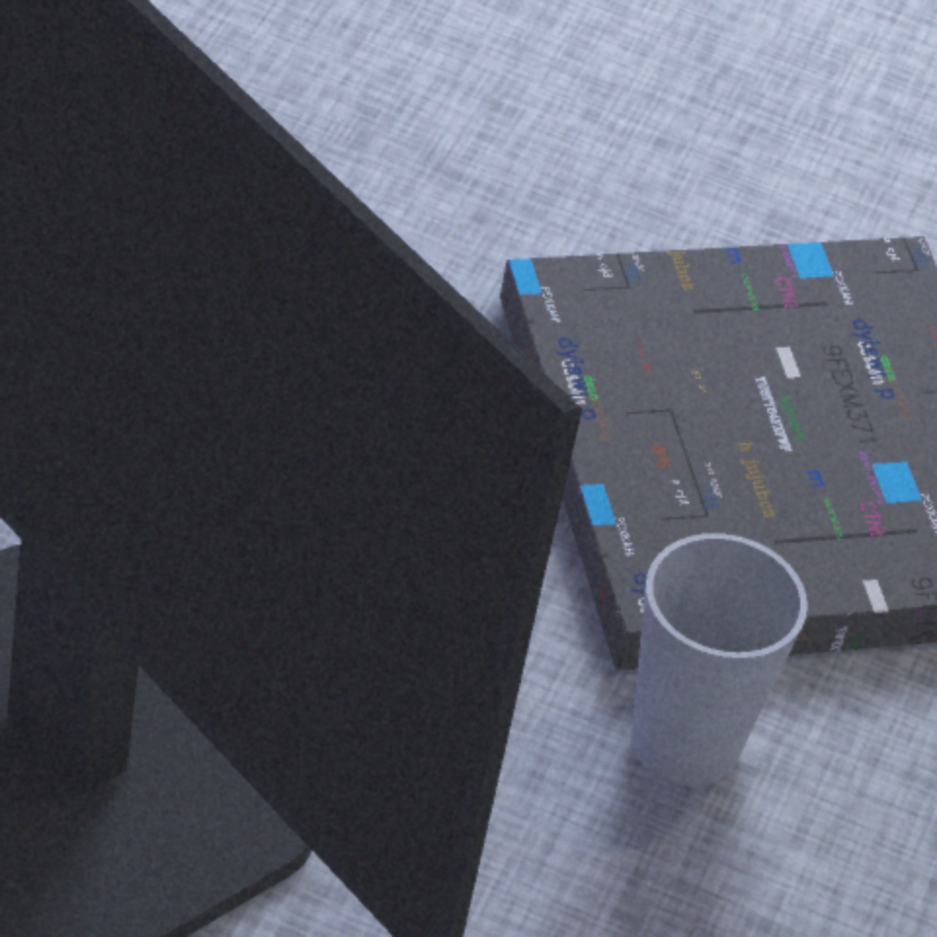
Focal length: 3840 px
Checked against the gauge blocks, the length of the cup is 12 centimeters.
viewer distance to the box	191 centimeters
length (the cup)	12 centimeters
